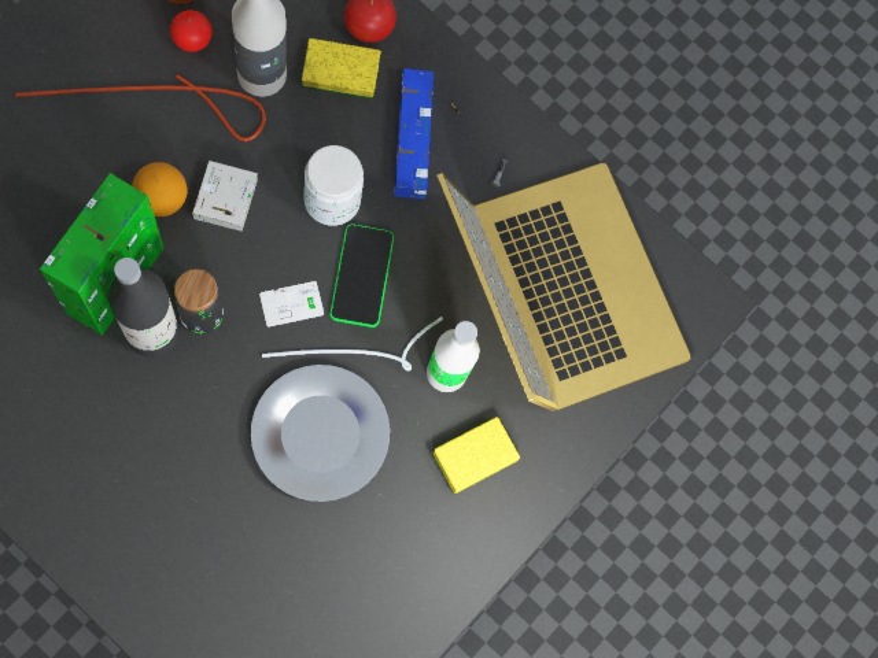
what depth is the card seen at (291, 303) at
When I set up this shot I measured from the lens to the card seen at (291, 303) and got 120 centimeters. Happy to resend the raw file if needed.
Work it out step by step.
Depth ≈ 120.0 cm (your figure)
Answer: 120.0 cm
